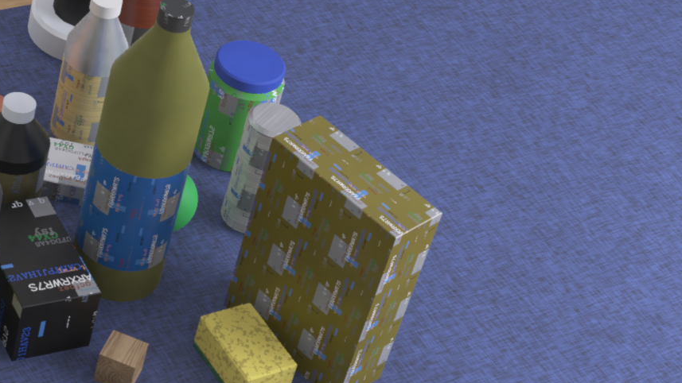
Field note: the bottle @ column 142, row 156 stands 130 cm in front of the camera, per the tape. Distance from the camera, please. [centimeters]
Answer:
That's 130 cm.
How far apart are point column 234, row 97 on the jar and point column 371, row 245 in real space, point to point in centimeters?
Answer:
Straight line: 25 cm.
